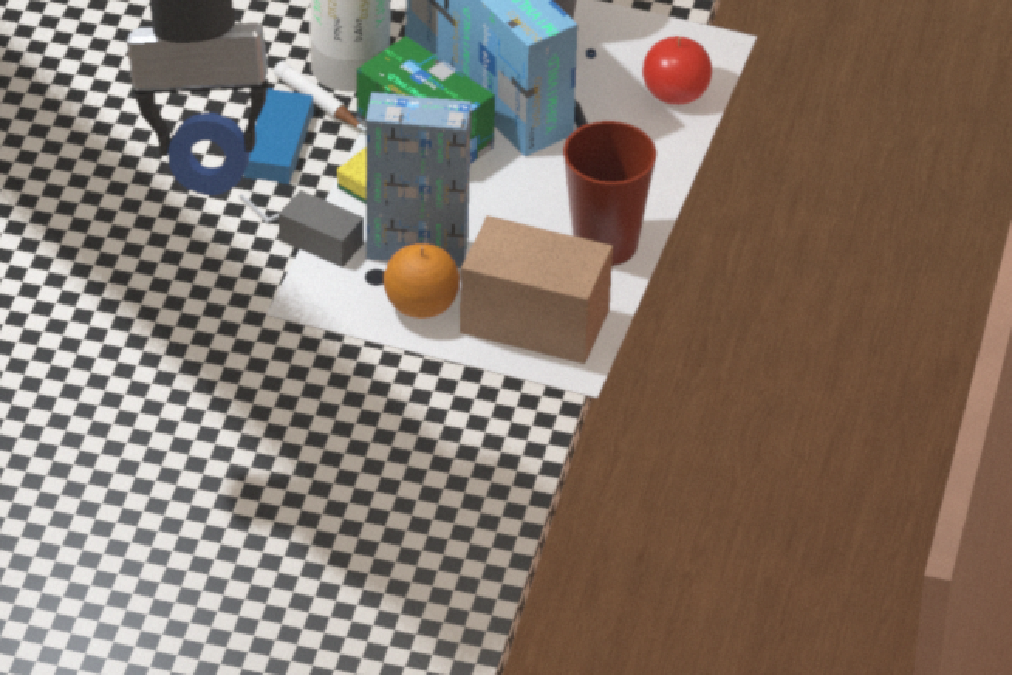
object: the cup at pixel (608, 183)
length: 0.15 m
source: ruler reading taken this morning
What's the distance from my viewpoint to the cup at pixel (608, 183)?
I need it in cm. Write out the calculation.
Actual size = 15.0 cm, as given
Edge pixels: (609, 121), (609, 243)
Size in pixels = 243 - 121 = 122 px
Focal length ~ 4980 px
Depth = focal length * actual size / size in pixels = 4980 * 15.0 / 122 = 612.3 cm
